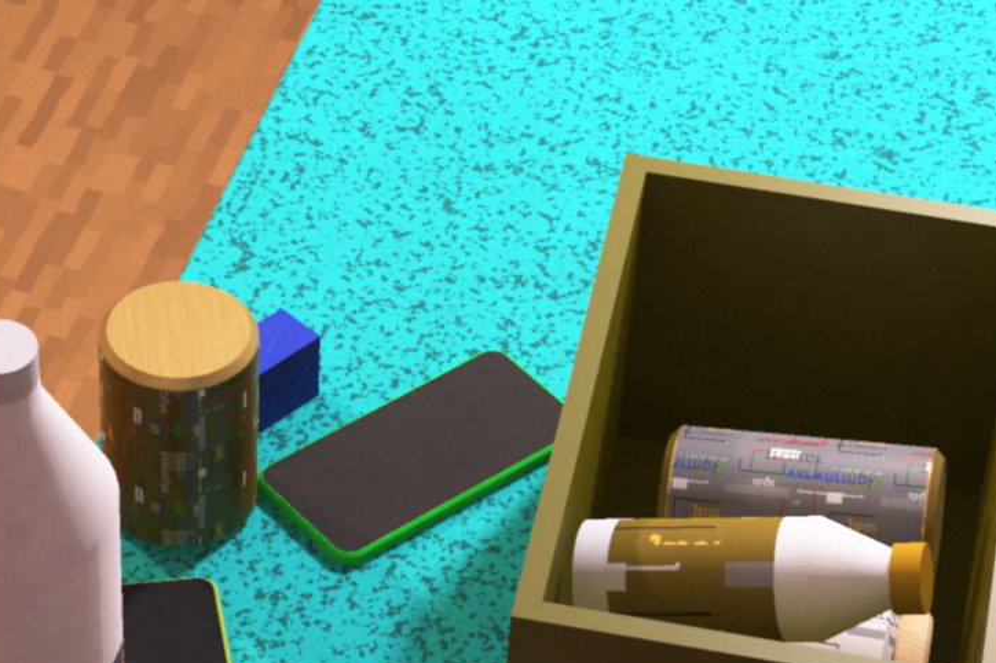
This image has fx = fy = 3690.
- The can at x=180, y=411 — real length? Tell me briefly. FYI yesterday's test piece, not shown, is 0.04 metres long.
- 0.13 metres end to end.
